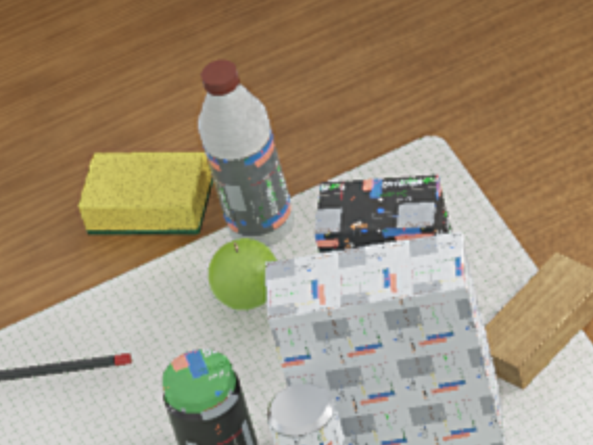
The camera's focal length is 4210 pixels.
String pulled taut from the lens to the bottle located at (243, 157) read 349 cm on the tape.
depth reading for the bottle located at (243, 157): 349 cm
